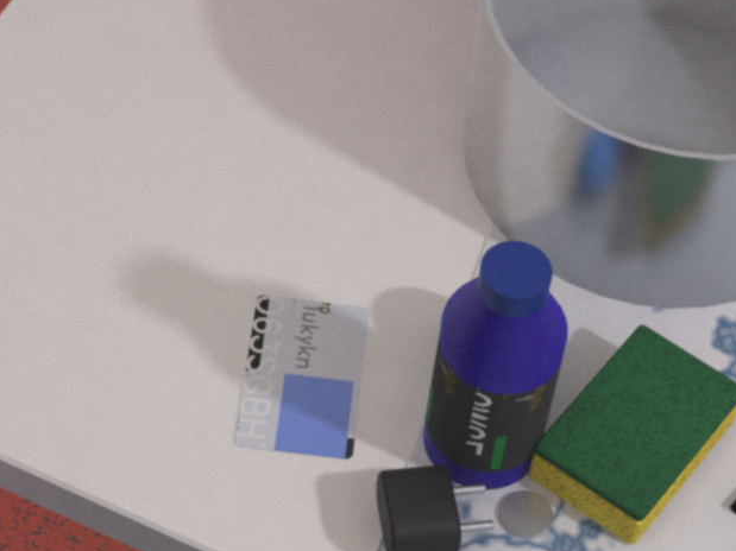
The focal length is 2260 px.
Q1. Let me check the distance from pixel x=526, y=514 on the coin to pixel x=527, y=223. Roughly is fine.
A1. Looks like 15cm.

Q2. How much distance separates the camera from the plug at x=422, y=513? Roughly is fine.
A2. 98cm.

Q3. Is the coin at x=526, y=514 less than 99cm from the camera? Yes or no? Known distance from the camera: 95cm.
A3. Yes

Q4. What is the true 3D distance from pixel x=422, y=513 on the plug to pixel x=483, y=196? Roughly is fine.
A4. Straight line: 19cm.

